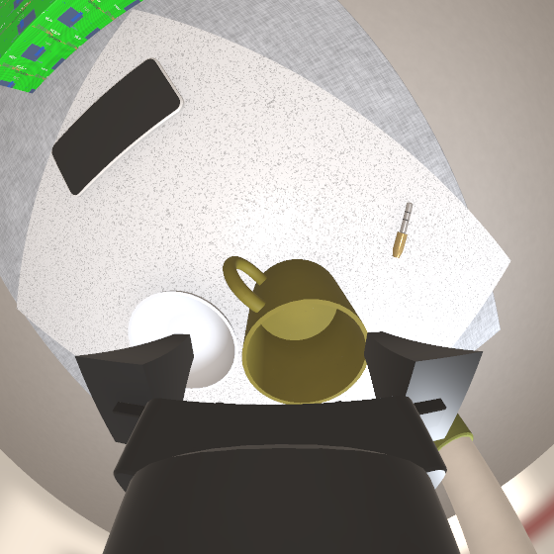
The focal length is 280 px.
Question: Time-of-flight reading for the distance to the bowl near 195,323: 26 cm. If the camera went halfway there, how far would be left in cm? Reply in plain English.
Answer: It works out to 13 cm.

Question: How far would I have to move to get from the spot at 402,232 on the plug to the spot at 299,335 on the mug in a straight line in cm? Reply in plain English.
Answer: 14 cm

